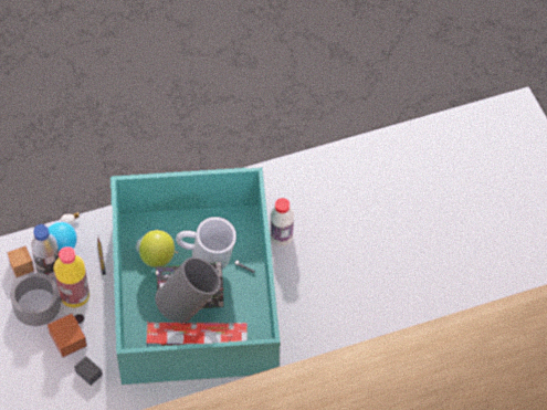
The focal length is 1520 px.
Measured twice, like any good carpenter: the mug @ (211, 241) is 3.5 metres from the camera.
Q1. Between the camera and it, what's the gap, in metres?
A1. 3.5 metres.

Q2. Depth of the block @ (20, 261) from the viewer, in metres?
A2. 3.48 metres from the camera.

